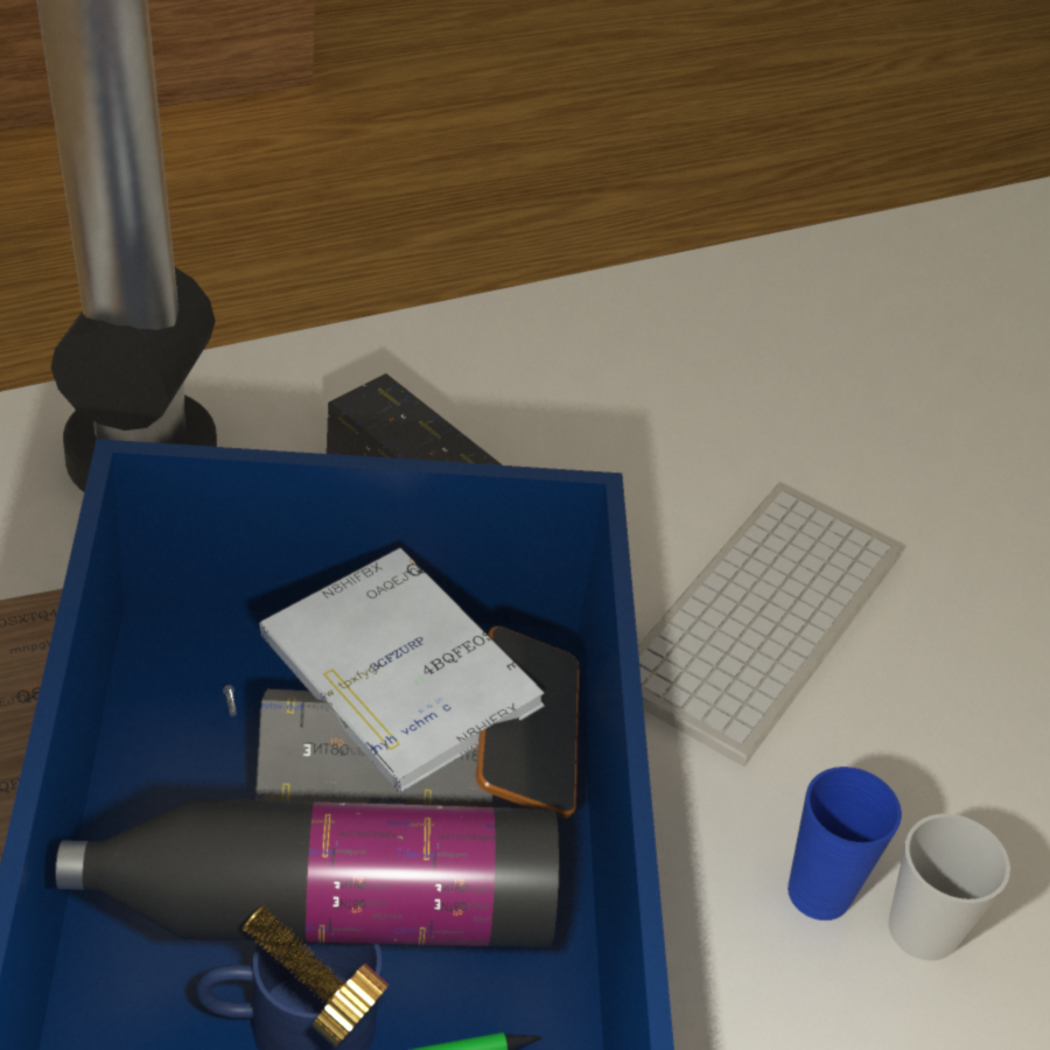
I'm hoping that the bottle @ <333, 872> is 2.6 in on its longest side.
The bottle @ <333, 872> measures 3.4 in across.
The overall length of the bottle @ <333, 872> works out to 12.3 in.
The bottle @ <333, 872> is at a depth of 42.9 in.
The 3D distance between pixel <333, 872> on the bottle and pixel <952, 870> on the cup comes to 18.8 in.
